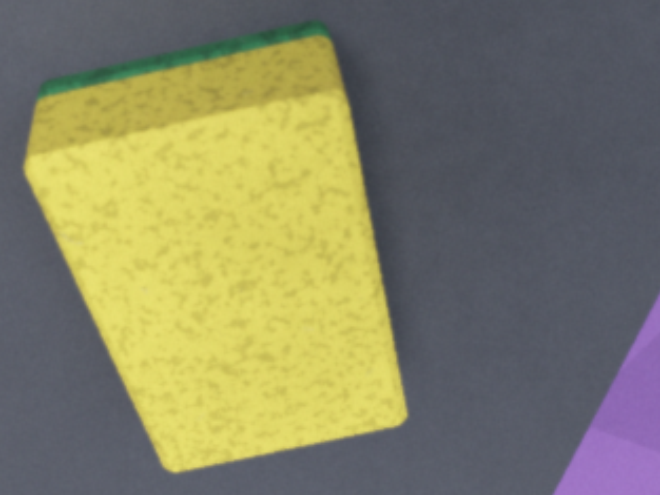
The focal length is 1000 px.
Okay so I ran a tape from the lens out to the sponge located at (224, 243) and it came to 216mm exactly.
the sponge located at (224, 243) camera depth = 216mm
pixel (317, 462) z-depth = 316mm
